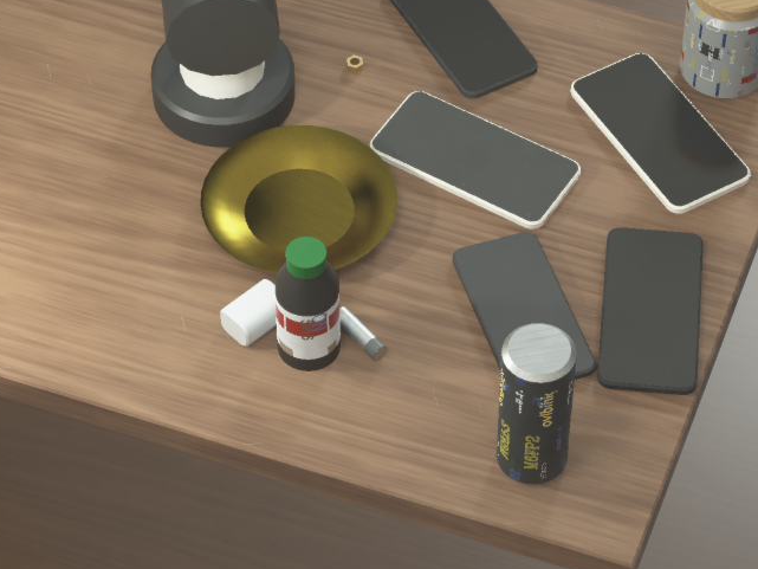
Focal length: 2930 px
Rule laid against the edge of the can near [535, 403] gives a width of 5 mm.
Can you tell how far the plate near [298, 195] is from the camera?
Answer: 234 cm
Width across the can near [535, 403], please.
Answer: I think there's been a mix-up: it looks like 5 cm, not 5 mm.
